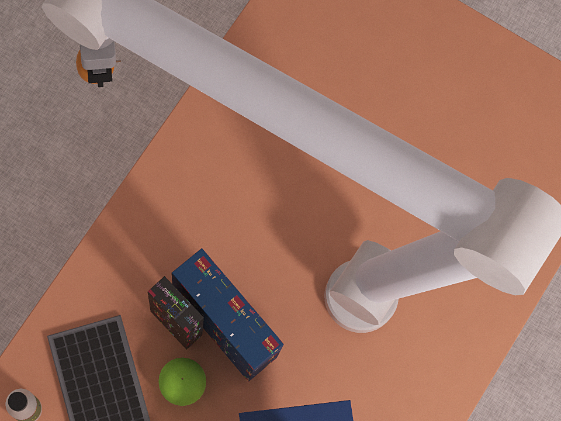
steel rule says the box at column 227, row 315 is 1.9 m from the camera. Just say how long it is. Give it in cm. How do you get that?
Depth ≈ 190.0 cm, as given
Edges: (182, 263), (267, 365)
Span in pixels = √((267 - 182)² + (365 - 263)²) = 133 px
Focal length ≈ 1250 px
Actual span = depth × span in pixels / focal length = 190.0 × 133 / 1250 = 20.2 cm
